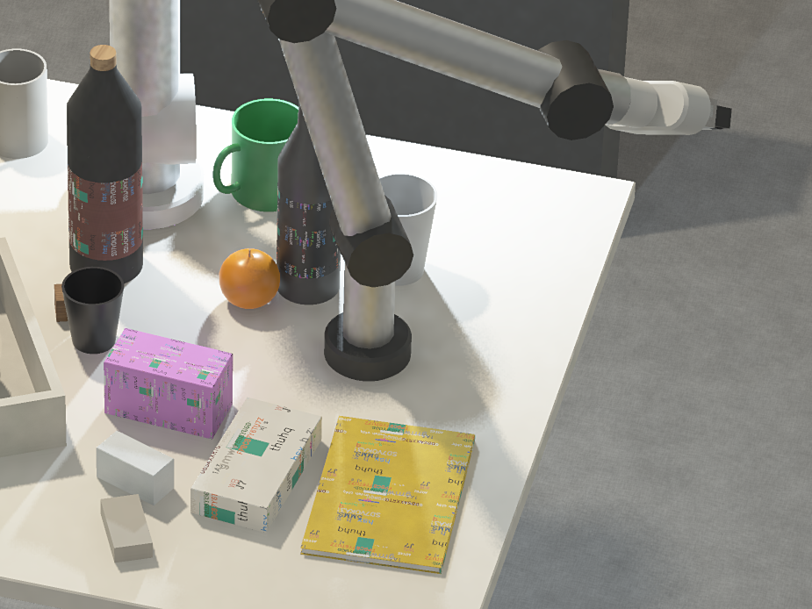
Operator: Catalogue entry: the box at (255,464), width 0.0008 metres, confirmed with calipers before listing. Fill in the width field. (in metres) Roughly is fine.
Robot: Roughly 0.1 metres. The 0.0008 metres figure must have the wrong number or unit.
